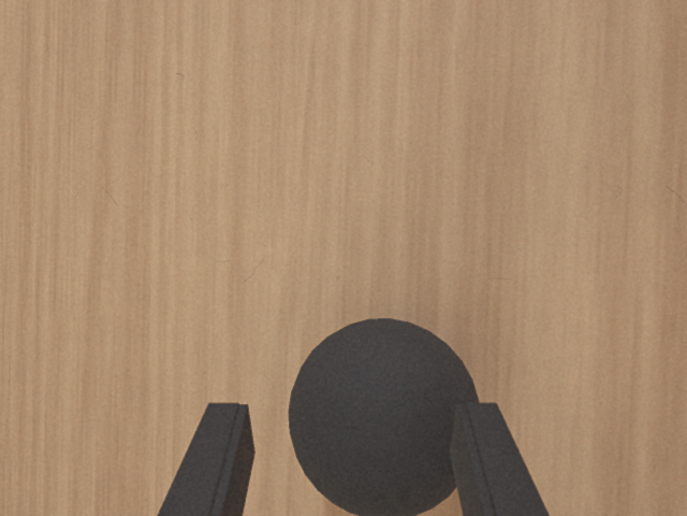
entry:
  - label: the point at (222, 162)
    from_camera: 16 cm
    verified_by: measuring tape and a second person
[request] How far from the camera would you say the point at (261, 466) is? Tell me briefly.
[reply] In camera coordinates, the point at (261, 466) has a depth of 15.8 cm.
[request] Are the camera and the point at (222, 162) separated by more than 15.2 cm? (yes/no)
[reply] yes
